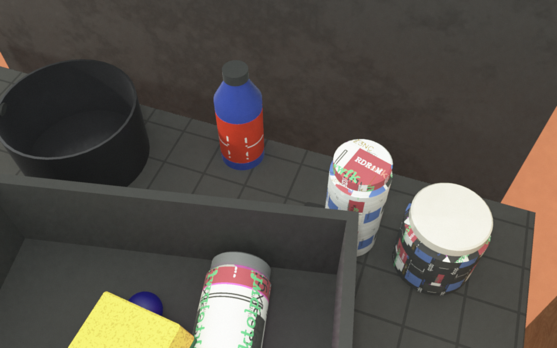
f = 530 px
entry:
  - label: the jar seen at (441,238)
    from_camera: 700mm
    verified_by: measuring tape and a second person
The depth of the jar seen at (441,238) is 700mm.
